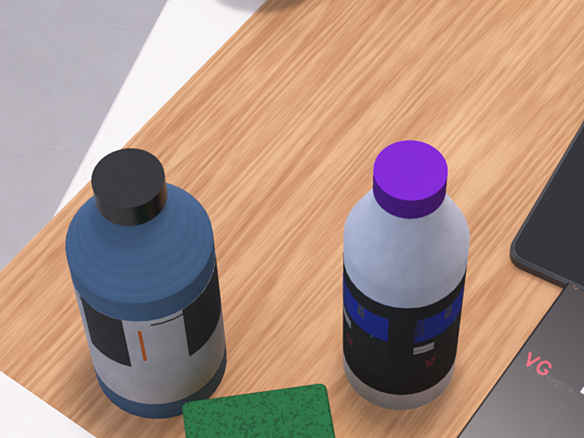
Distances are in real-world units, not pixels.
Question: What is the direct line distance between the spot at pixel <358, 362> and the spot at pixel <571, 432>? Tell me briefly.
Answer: Approximately 7.9 in.

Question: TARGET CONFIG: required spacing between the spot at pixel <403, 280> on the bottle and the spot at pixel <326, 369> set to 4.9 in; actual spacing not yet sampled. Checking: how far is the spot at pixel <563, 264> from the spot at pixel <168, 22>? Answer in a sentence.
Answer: I'd say 10.4 in.

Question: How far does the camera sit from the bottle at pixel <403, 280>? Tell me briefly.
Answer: Approximately 26.9 in.

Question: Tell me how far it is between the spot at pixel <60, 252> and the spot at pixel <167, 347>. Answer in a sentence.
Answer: My estimate is 5.1 in.

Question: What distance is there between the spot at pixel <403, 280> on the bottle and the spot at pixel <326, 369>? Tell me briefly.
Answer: Around 4.7 in, point to point.

